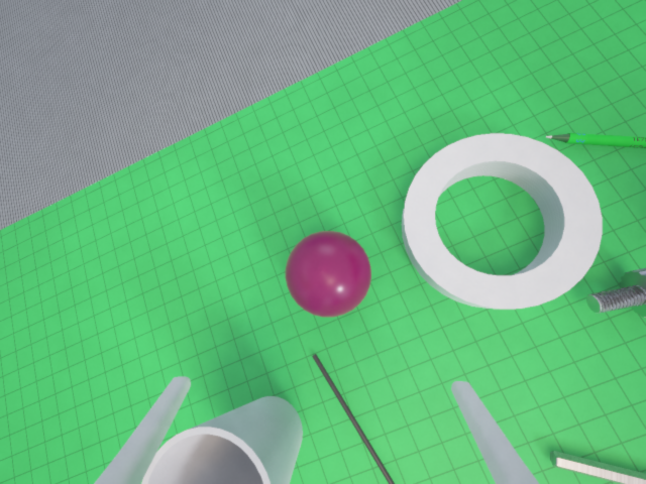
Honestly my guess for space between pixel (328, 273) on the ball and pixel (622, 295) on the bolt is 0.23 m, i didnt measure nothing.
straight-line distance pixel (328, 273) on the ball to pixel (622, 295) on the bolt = 0.172 m
